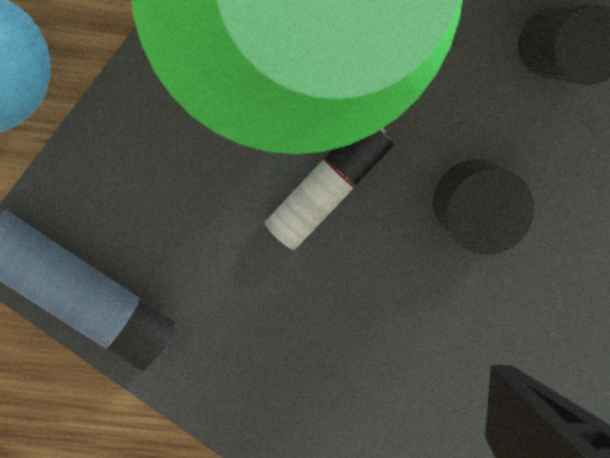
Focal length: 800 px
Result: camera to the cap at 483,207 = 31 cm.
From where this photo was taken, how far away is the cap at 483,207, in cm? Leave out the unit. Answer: 31
